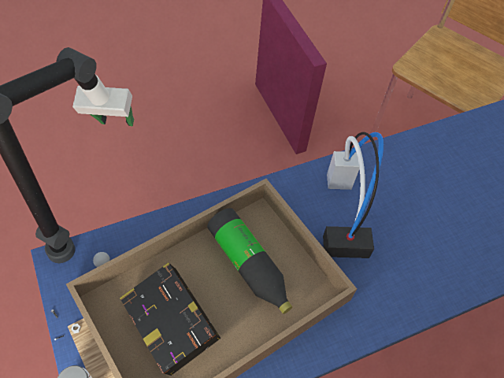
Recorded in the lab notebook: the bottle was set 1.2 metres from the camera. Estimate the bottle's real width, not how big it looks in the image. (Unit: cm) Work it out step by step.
Distance from the camera ≈ 120.0 cm (your figure)
Edges: (238, 272), (265, 253)
Size in the image = √((265 − 238)² + (272 − 253)²) = 33 px
Focal length ≈ 530 px
True size = distance from the camera × size in the image ÷ focal length = 120.0 × 33 ÷ 530 = 7.5 cm
